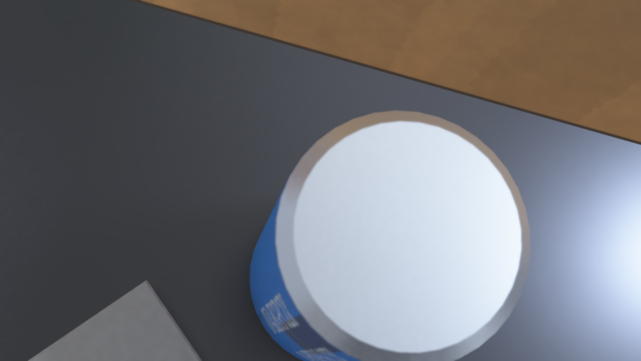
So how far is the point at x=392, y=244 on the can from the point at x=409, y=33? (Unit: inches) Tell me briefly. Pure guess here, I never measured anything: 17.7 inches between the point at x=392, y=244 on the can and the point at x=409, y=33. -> My estimate is 28.7 inches.
